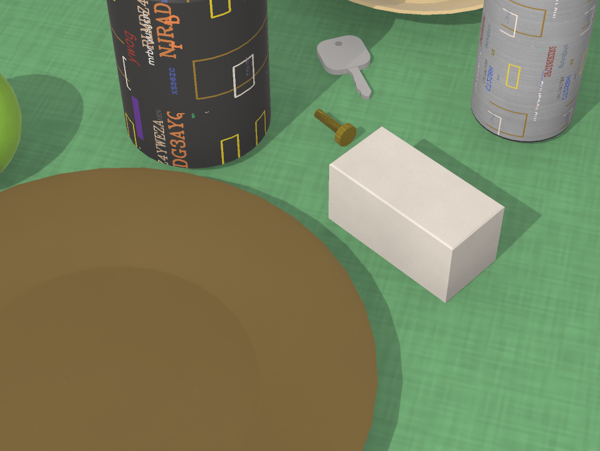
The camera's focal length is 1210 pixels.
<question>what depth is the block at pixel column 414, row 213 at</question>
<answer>Approx. 21.1in.</answer>
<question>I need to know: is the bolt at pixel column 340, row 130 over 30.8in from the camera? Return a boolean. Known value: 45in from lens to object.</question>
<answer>True</answer>
